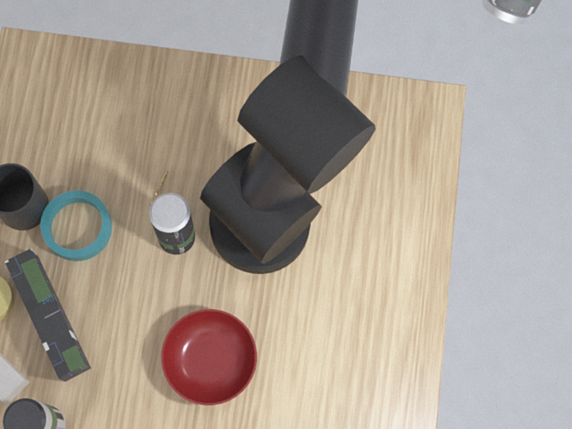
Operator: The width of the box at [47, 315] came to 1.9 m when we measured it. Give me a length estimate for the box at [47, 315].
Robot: 0.183 m
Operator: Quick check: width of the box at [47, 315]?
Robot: It looks closer to 0.044 m, so I'd double-check that 1.9 m.
